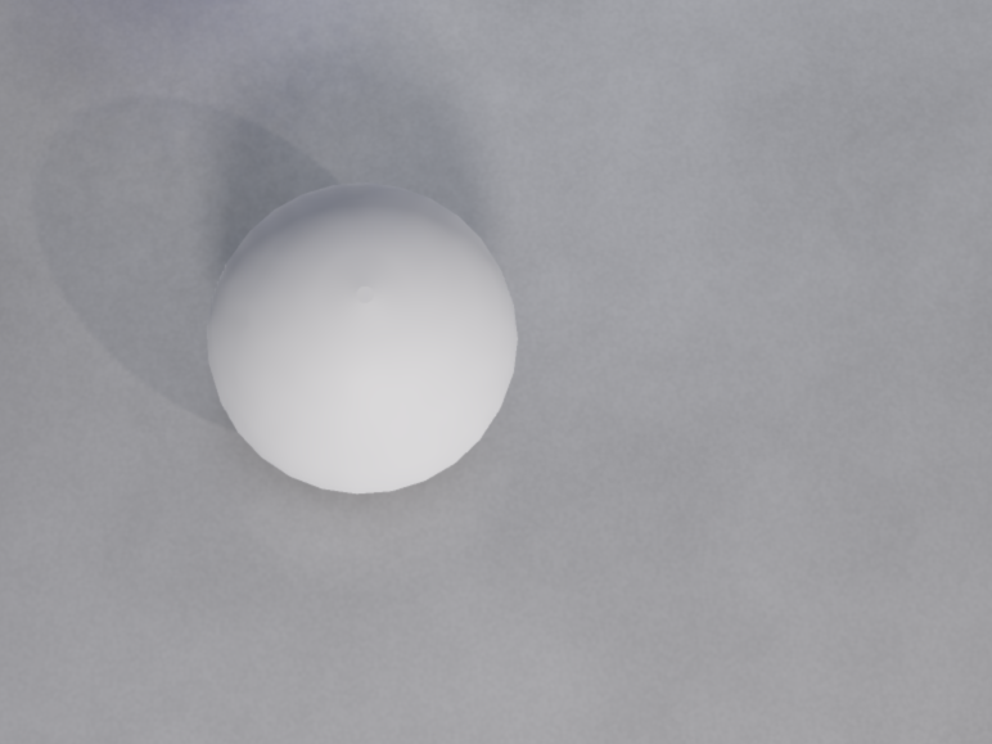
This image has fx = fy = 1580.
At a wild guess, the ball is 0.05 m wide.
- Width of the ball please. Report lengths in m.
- about 0.041 m
